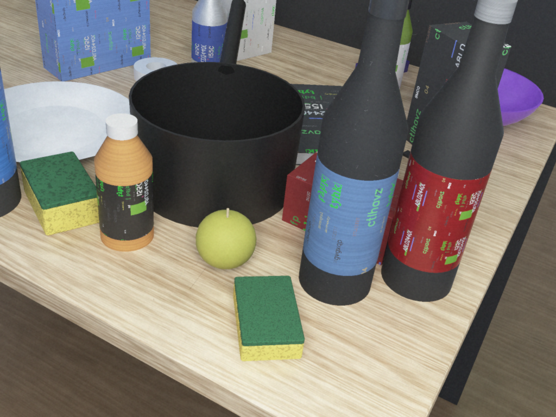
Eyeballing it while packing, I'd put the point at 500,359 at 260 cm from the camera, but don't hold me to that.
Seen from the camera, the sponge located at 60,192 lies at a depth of 68.6 cm.
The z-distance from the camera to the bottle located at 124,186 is 63.3 cm.
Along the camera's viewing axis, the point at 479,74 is 54 cm out.
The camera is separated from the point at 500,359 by 172.7 cm.
